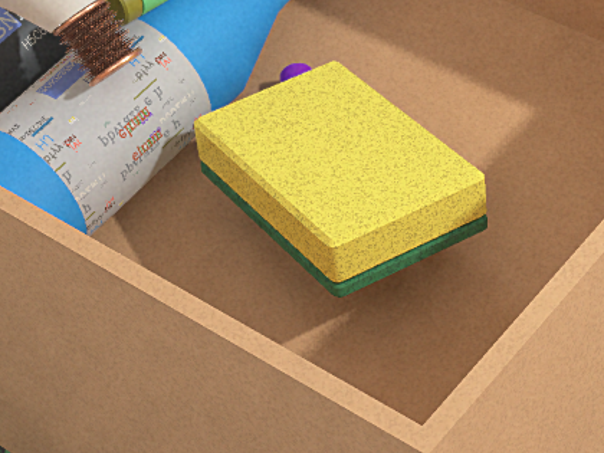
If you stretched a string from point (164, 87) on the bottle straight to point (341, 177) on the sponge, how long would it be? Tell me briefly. Approximately 0.094 metres.
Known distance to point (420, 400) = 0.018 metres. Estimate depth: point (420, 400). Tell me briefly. I think there's been a mix-up: it looks like 0.72 metres, not 0.018 metres.
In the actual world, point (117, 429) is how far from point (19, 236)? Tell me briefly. About 0.087 metres apart.
